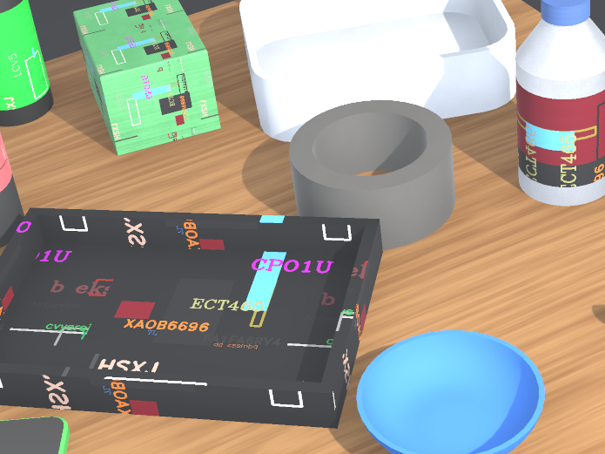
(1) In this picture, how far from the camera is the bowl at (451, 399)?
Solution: approx. 75.3cm
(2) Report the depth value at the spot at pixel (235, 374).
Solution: approx. 79.1cm
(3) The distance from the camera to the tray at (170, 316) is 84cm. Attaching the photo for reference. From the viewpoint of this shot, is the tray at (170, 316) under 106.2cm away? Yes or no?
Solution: yes
